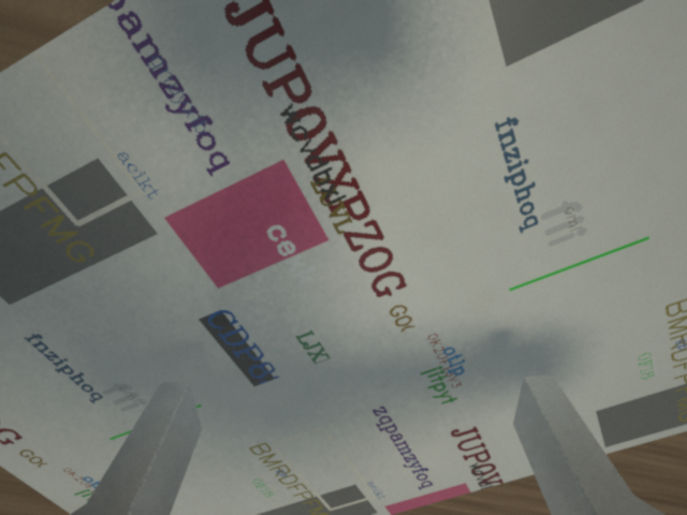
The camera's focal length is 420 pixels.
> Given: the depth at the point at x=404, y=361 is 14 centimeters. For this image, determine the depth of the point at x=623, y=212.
~11 centimeters
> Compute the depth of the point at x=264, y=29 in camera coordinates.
~9 centimeters
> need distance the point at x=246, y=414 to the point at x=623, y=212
~14 centimeters
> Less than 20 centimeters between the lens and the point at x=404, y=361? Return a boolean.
True
